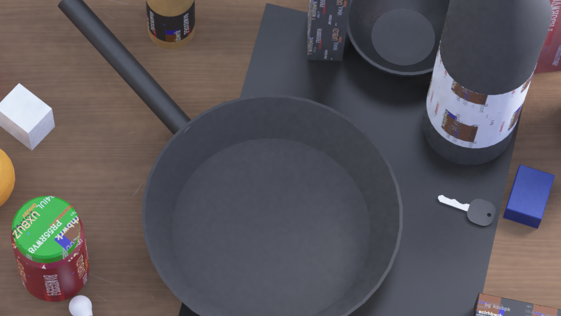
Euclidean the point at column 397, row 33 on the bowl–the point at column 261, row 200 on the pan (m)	0.2
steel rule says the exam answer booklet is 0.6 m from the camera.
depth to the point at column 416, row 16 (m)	1.9
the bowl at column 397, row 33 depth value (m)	1.9
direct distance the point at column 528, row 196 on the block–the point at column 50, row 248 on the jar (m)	0.5
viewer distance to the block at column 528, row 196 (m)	1.8
